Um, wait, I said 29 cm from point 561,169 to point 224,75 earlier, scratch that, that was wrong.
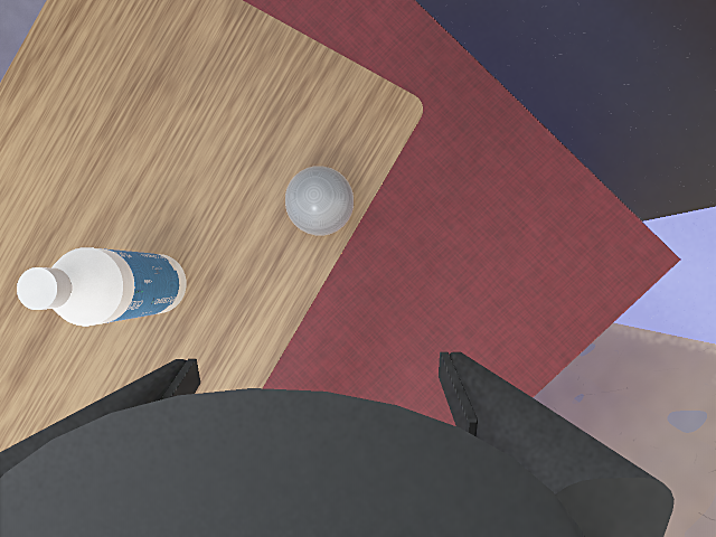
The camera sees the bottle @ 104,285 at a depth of 31 cm.
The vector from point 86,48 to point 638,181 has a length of 69 cm.
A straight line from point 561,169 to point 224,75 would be 37 cm long.
